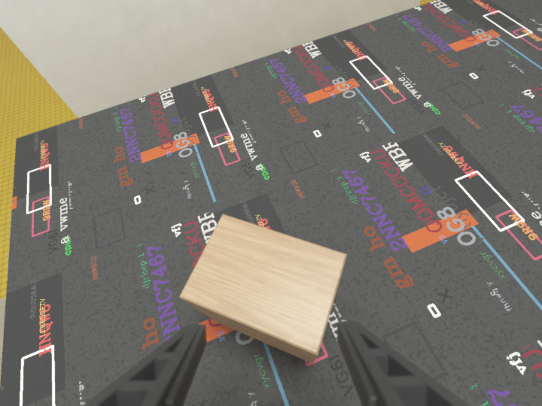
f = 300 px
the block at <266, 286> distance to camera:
16.1 cm
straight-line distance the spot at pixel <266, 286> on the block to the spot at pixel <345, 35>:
36.9 cm
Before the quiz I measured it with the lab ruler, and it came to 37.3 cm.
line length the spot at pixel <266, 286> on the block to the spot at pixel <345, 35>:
37.3 cm
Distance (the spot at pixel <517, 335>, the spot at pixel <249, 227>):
20.4 cm
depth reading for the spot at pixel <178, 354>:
7.7 cm
